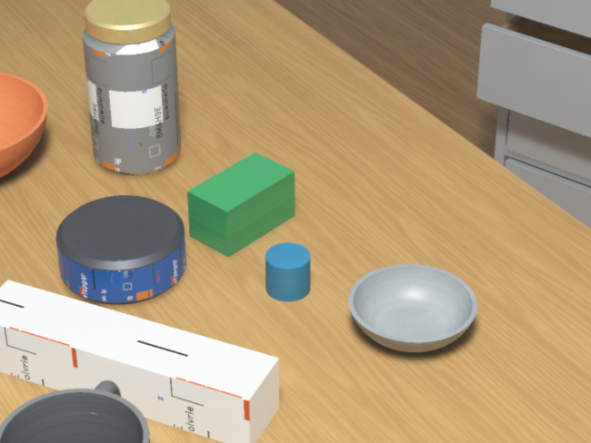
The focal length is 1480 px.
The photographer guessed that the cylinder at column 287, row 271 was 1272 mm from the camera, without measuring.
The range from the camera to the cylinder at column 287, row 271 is 955 mm.
